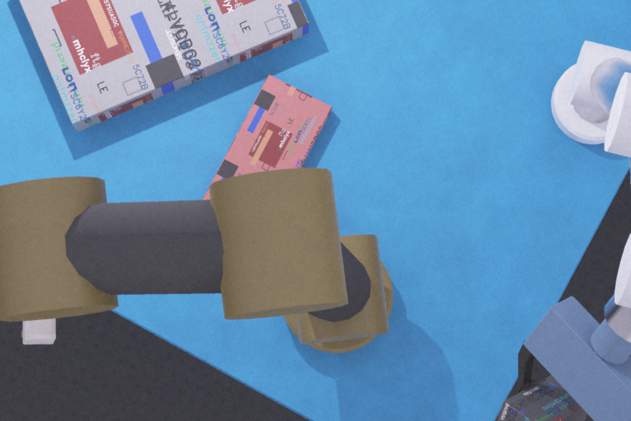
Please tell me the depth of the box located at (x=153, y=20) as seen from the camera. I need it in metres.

2.23

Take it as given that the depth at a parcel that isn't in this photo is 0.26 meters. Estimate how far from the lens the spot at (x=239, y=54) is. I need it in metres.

2.24

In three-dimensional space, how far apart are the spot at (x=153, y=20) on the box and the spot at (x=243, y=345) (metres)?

0.4

